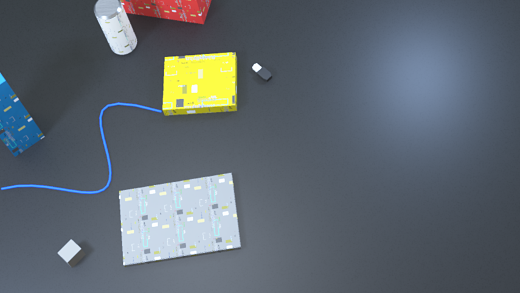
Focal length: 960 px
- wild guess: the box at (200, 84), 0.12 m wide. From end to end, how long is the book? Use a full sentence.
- The true length of the book, not its pixel size, is 0.2 m.
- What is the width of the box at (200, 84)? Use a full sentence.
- The physical width of the box at (200, 84) comes out to 0.14 m.
